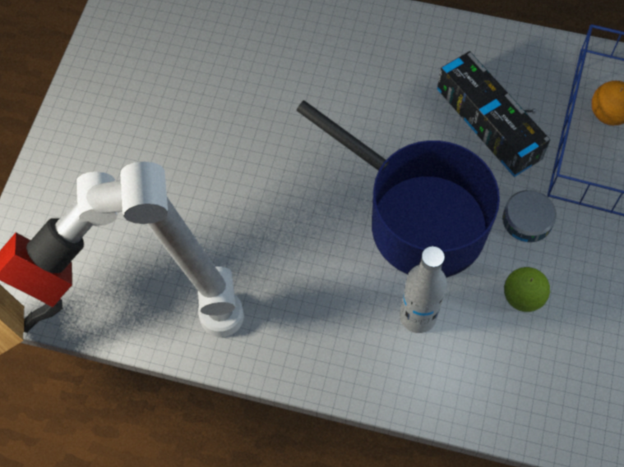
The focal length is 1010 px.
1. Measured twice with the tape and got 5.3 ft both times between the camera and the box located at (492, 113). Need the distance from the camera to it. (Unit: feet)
5.3 ft
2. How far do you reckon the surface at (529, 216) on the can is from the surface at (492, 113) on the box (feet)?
0.6 ft
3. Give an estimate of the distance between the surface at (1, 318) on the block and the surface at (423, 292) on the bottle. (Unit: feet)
1.9 ft
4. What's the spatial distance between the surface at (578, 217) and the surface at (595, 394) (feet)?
1 ft
